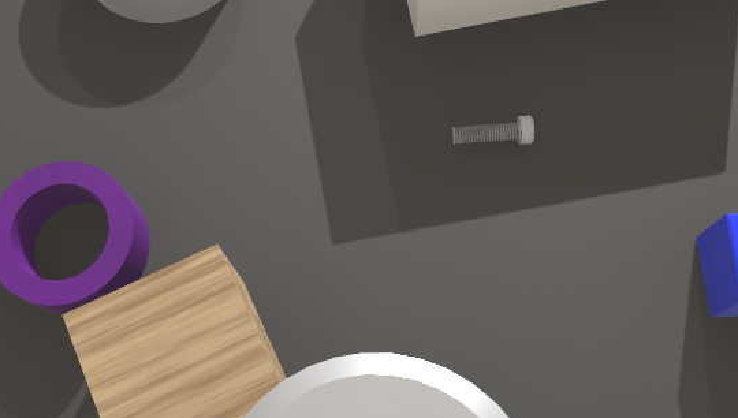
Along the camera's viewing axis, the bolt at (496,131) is 28.1 centimeters out.
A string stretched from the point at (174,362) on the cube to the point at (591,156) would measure 15.3 centimeters.
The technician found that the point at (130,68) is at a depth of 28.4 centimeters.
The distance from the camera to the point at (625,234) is 26.3 centimeters.
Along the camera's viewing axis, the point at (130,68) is 28.4 centimeters out.
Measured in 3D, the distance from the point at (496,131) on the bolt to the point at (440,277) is 4.9 centimeters.
